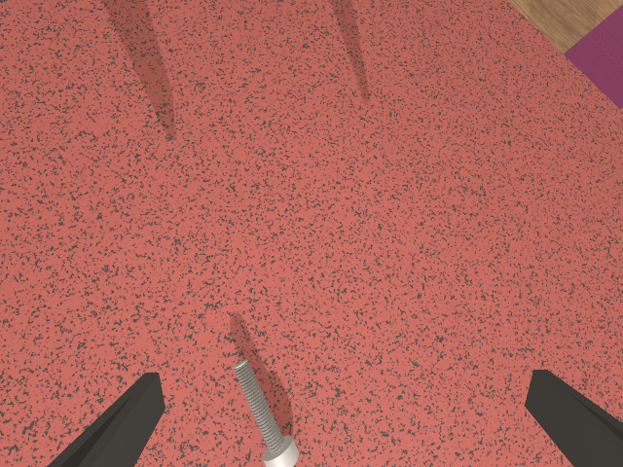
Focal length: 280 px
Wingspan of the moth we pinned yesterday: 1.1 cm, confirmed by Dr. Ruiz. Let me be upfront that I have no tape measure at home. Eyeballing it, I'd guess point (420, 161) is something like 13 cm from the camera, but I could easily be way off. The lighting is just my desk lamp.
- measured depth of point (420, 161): 18 cm
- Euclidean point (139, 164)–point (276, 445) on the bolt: 16 cm
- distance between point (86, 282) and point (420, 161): 20 cm
